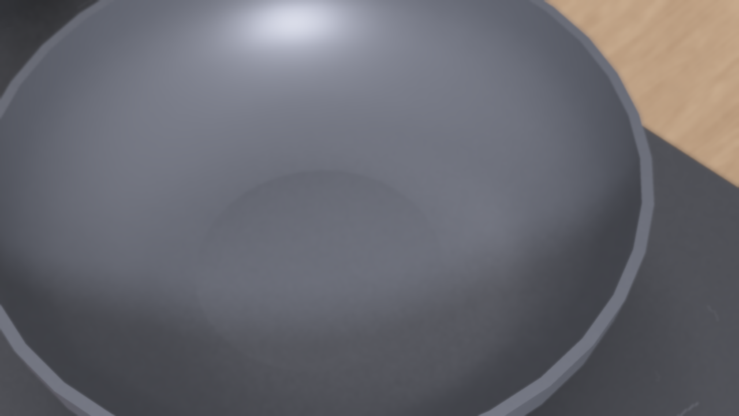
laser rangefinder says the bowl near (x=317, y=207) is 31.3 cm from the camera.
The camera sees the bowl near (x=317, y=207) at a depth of 31.3 cm.
